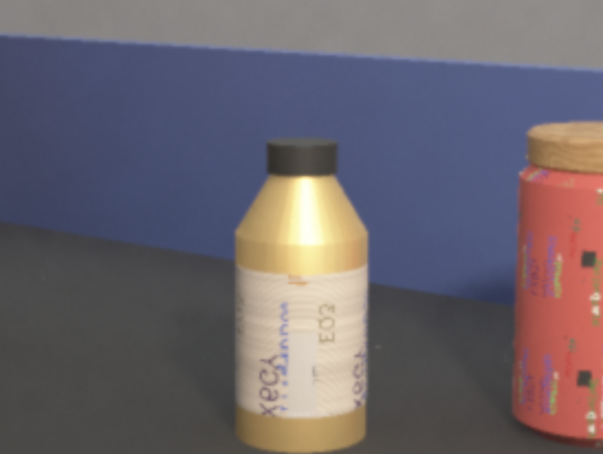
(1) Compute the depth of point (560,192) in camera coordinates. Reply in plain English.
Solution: Roughly 24.9 inches from the viewpoint.
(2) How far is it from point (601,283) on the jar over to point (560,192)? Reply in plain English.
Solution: Looks like 1.6 inches.
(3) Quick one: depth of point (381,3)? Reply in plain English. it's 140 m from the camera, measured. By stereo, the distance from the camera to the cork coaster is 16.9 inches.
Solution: Roughly 140.3 inches. The 140 m figure must have the wrong number or unit.
